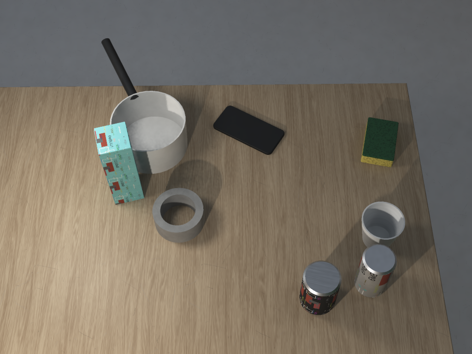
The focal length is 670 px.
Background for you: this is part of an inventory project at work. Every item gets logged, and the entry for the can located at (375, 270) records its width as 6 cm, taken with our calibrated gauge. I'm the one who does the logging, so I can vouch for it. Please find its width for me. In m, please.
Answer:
That's given as 0.06 meters.
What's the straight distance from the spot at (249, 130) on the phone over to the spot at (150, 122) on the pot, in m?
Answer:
0.23 meters
